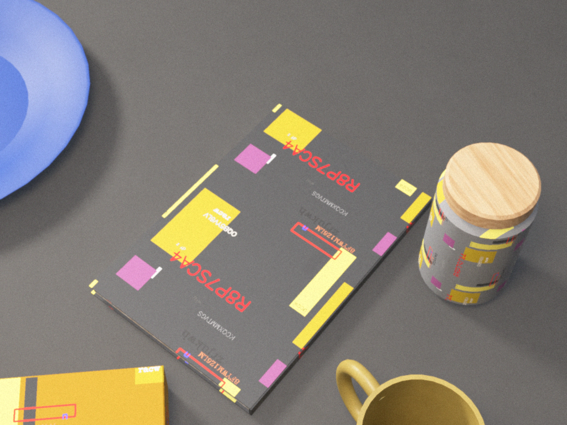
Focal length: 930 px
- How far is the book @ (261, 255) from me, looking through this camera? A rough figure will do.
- 0.69 m.
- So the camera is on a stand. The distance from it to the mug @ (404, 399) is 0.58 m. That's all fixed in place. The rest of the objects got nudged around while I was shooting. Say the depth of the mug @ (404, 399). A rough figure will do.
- 0.58 m.
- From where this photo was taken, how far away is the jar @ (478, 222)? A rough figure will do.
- 0.6 m.
